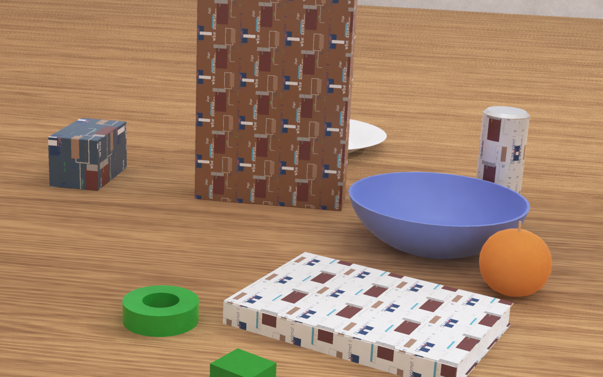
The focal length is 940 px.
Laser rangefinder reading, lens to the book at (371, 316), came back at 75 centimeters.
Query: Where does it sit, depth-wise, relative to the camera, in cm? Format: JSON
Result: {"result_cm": 75}
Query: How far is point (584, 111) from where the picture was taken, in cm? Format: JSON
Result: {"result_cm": 168.2}
